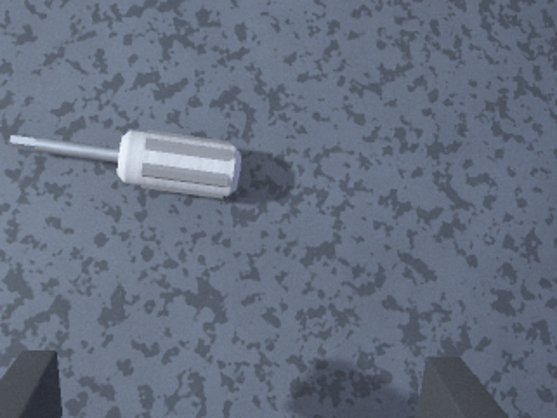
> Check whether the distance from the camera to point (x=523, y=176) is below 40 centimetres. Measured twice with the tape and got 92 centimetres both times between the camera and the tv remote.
Yes
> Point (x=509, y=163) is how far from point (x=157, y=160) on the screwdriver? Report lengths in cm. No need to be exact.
Around 18 centimetres
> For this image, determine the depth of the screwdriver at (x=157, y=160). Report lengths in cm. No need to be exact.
Around 21 centimetres
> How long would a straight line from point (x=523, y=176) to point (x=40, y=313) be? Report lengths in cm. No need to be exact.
Around 24 centimetres
